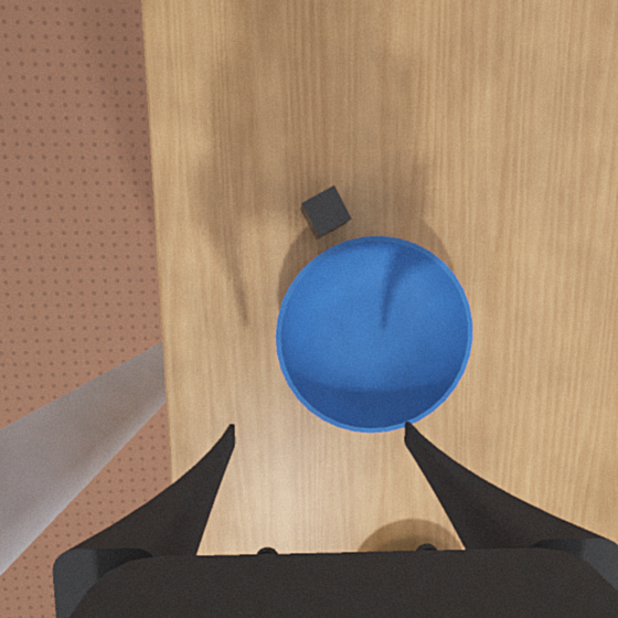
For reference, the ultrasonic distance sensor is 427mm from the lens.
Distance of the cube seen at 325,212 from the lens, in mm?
About 196mm from the camera.
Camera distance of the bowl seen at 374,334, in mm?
About 223mm.
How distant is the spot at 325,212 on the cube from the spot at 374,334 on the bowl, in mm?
They're about 86mm apart.
